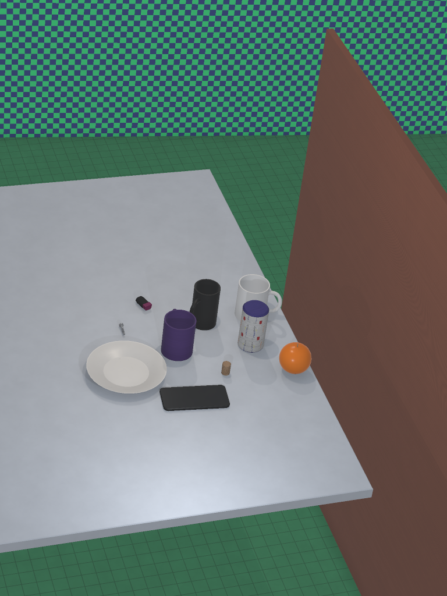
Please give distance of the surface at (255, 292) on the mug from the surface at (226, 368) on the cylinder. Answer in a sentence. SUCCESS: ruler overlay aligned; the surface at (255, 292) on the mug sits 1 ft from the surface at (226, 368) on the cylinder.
From the surface at (255, 292) on the mug to the surface at (226, 368) on the cylinder it is 1 ft.
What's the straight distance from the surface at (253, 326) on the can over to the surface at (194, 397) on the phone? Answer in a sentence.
The Euclidean distance from the surface at (253, 326) on the can to the surface at (194, 397) on the phone measures 0.8 ft.
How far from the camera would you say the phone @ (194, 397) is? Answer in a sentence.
The distance from the camera to the phone @ (194, 397) is 13.2 ft.
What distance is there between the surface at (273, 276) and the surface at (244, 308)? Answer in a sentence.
The straight-line distance between the surface at (273, 276) and the surface at (244, 308) is 6.4 ft.
